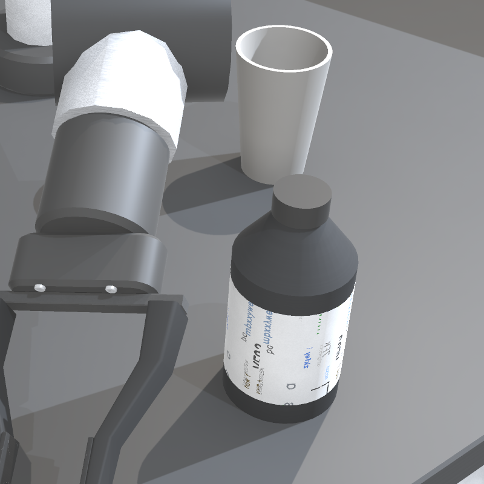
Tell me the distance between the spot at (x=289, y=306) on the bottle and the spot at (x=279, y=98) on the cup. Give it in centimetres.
about 22.3 cm

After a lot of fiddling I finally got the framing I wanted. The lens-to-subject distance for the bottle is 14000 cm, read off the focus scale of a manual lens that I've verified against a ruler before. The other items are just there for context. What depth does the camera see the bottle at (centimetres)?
About 58.3 cm, going by the photo. Is 14000 cm a typo?

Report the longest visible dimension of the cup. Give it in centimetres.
about 11.1 cm

